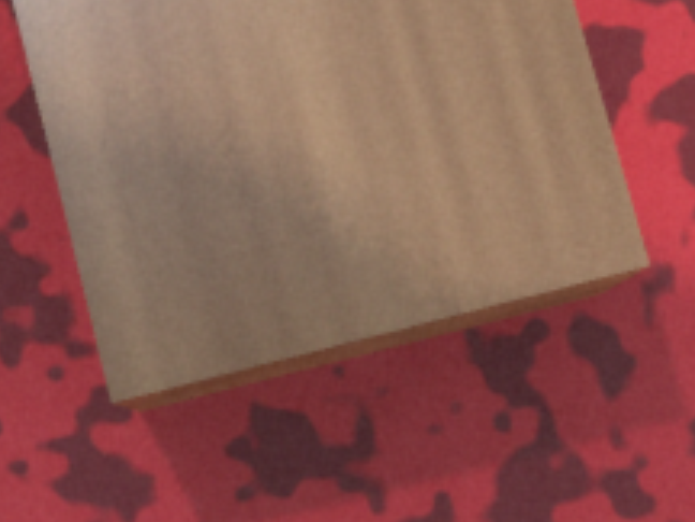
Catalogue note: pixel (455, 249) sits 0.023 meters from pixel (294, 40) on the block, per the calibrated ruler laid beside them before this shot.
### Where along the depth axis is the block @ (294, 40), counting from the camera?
0.143 meters

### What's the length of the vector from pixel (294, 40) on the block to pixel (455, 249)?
0.023 meters

